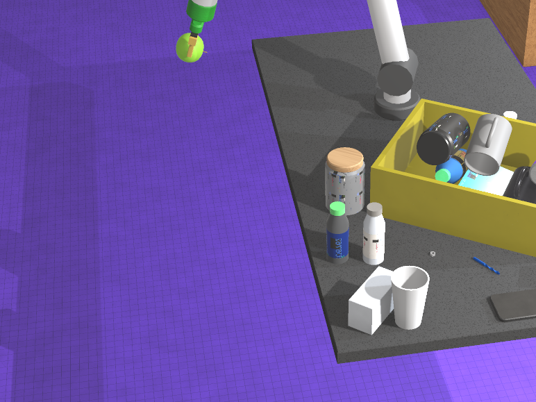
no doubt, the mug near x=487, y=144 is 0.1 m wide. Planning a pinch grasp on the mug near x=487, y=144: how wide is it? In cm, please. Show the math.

Actual size = 10.0 cm (as stated)
No estimate is needed, so the answer is 10.0 cm.
